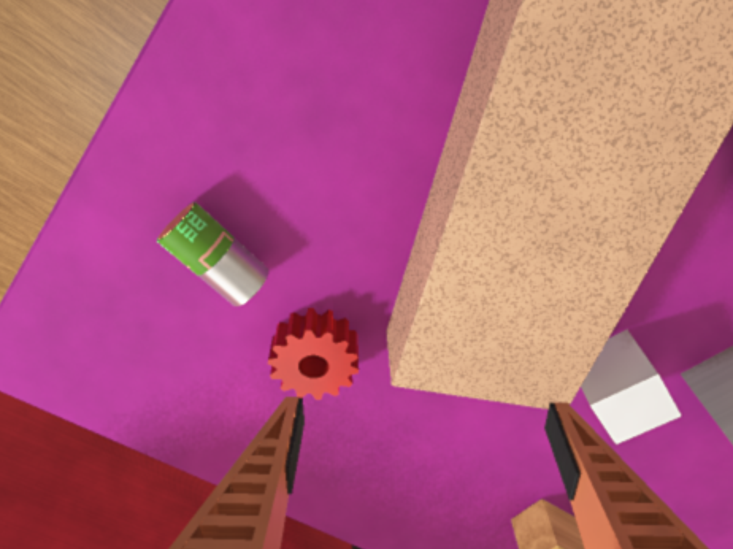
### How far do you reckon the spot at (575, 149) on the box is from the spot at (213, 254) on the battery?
166 mm

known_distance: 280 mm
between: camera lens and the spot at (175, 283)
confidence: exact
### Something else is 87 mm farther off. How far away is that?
367 mm

